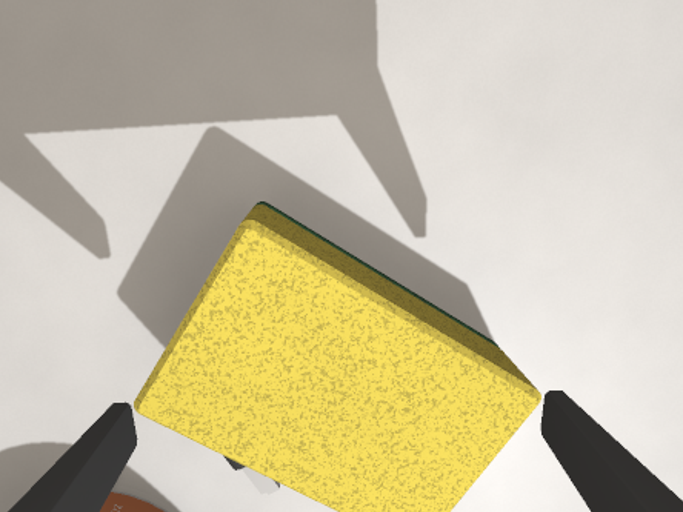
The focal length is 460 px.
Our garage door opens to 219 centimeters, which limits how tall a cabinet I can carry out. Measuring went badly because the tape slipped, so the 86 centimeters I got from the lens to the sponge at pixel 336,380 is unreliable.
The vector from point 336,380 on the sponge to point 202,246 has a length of 6 centimeters.
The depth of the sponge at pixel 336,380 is 13 centimeters.
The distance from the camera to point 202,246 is 16 centimeters.
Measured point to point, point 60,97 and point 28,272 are 6 centimeters apart.
